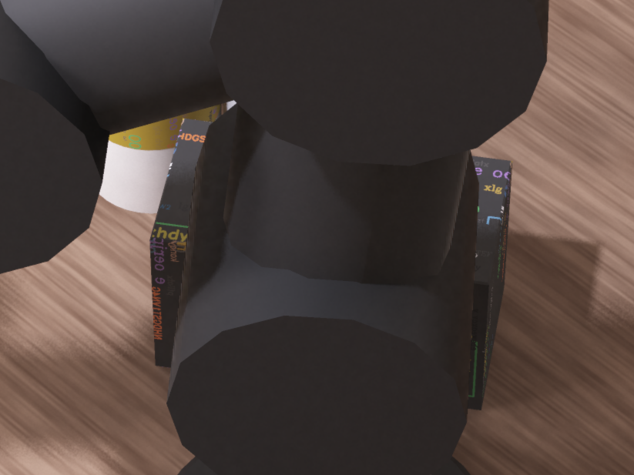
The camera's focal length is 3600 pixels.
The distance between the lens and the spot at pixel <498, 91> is 1126 millimeters.
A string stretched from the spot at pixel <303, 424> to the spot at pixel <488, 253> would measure 205 millimeters.
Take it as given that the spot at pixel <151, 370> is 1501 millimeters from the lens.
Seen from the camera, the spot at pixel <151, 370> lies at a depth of 1501 millimeters.
